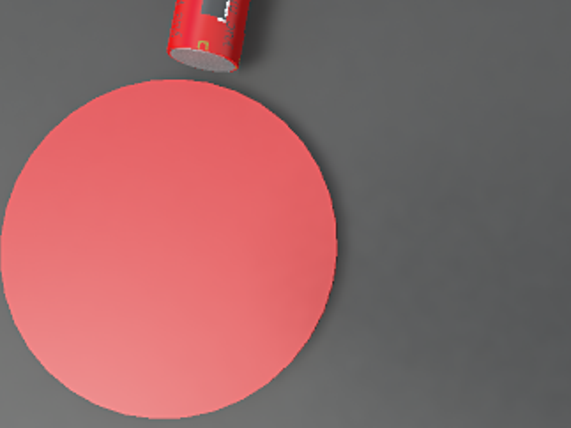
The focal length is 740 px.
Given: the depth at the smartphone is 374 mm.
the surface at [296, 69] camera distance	226 mm.
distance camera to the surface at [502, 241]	212 mm.
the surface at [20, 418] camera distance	225 mm.
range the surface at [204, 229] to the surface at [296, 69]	56 mm.
